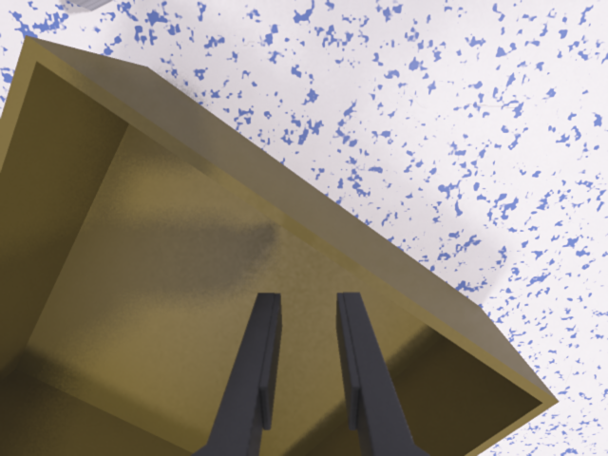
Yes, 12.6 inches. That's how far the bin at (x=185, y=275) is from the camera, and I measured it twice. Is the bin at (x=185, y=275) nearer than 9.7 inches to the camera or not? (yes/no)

no

